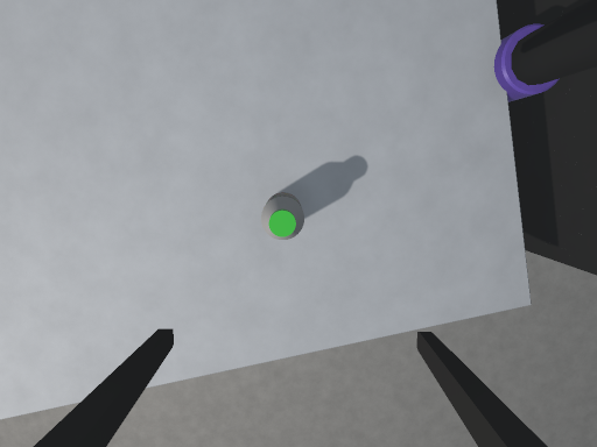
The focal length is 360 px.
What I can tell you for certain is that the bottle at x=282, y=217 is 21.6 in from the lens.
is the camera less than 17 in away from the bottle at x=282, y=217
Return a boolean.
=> False
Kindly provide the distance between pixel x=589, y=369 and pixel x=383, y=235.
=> Around 94.9 in
